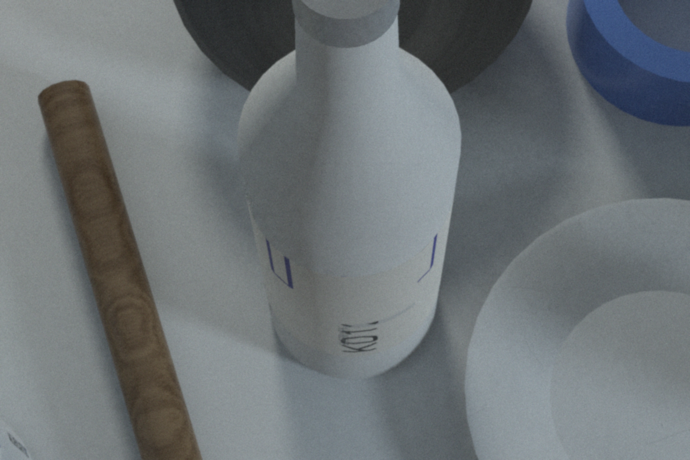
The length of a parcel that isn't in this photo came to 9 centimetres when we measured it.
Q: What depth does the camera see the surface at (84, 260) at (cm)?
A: 67.8 centimetres.
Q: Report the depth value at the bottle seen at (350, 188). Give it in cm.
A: 47.9 centimetres.
